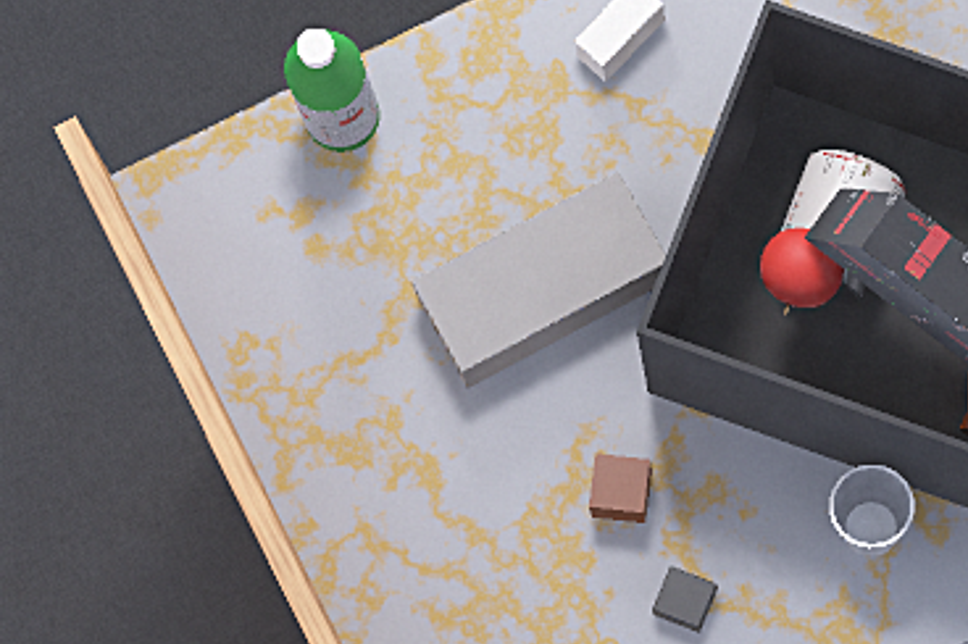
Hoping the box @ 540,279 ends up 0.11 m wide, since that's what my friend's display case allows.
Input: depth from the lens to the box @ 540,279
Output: 3.67 m.
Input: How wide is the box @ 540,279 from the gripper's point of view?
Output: 0.1 m.
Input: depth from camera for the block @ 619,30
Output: 3.73 m.
